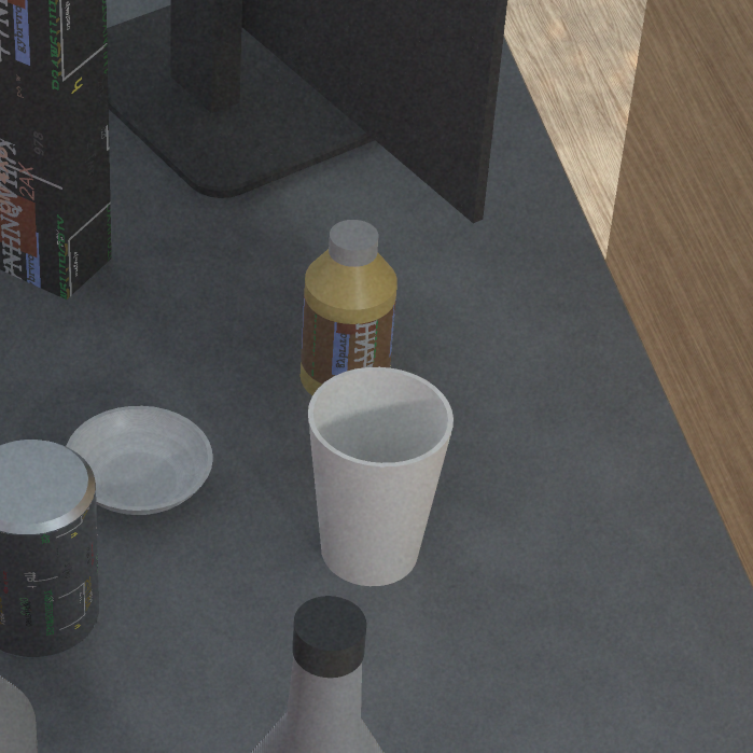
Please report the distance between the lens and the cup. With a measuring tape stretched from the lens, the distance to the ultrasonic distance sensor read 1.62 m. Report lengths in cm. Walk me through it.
Physical size ≈ 7.0 cm
Opposite edges: (315, 476), (438, 476)
Size in the image = 438 - 315 = 123 px
Focal length ≈ 2370 px
Depth = focal length * physical size / size in the image = 2370 * 7.0 / 123 = 134.9 cm
